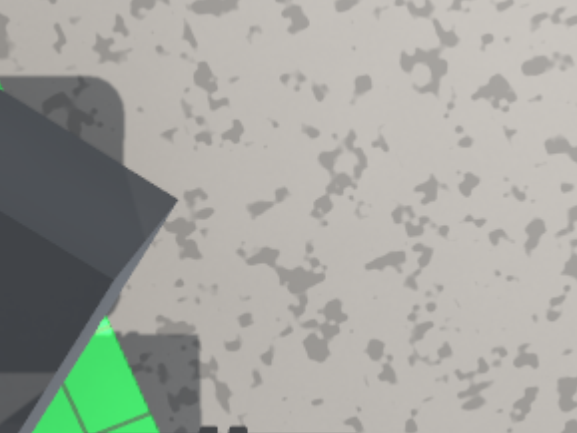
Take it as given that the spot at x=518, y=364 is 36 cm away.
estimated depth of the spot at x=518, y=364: 36 cm
